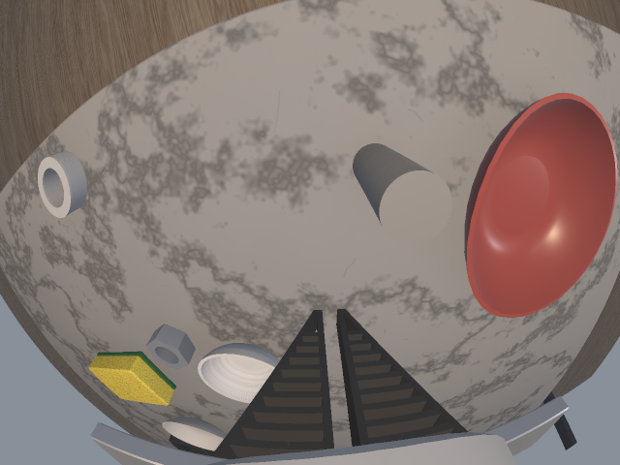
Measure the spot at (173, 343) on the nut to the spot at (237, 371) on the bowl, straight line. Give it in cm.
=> 6.7
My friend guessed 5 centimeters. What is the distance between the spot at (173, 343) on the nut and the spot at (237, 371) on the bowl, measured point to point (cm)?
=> 6.7
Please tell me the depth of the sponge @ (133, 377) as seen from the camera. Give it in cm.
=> 20.6
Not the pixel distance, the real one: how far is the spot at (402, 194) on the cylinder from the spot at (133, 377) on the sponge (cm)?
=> 30.4
